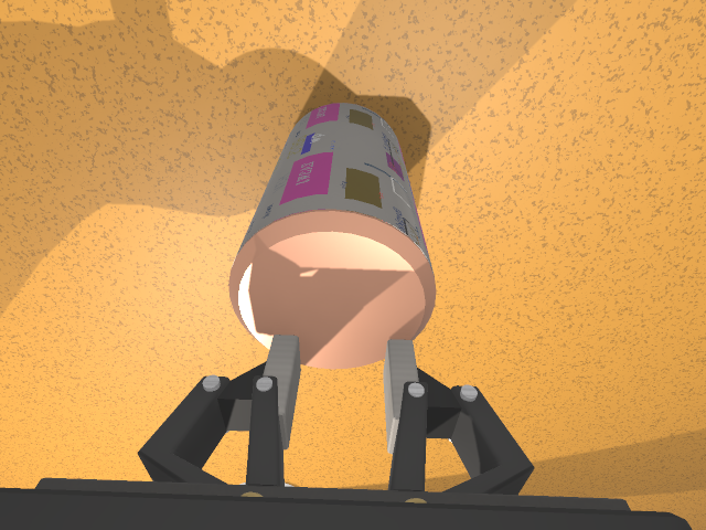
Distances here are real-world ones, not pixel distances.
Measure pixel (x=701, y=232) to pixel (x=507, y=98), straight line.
~164 mm.

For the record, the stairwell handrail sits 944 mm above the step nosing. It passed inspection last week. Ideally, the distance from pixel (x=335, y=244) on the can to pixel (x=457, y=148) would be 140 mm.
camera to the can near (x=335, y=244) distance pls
~103 mm.

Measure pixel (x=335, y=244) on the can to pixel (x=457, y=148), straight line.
~138 mm.

